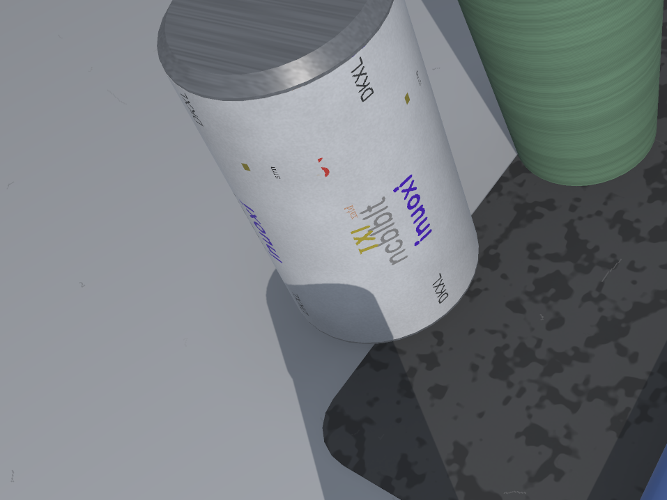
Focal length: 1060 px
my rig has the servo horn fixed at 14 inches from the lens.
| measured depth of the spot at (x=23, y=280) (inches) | 16.4 |
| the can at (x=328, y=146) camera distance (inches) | 10.7 |
